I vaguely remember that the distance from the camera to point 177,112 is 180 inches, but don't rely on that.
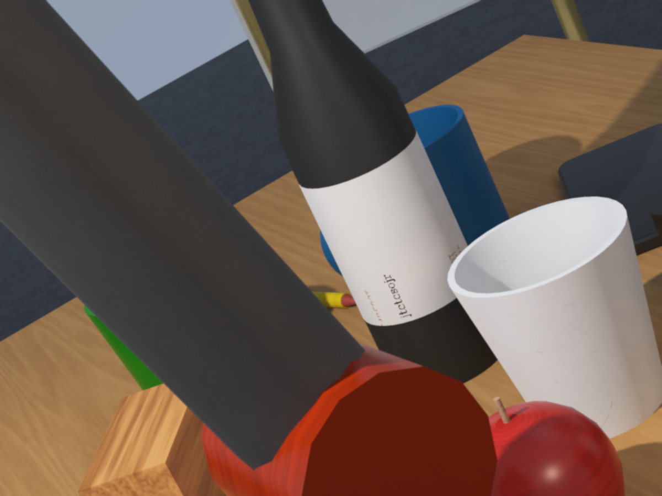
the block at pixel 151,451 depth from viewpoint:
27.9 inches.
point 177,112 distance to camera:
191.1 inches.
